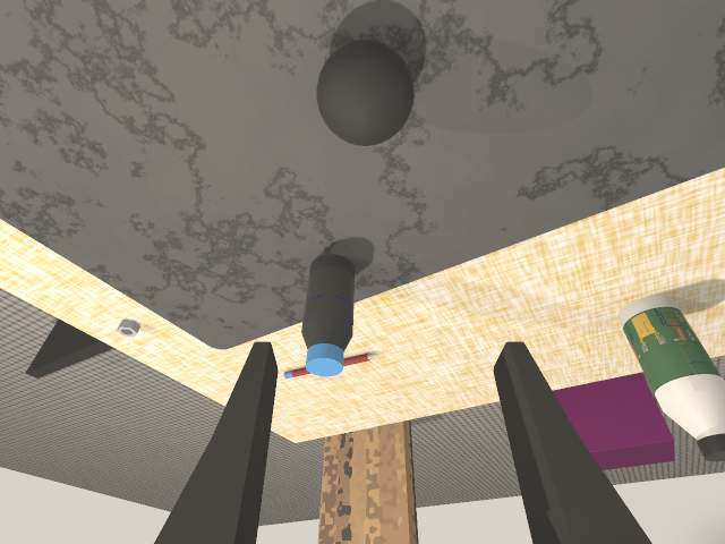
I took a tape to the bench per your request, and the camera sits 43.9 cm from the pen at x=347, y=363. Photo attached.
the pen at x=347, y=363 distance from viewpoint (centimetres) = 43.9
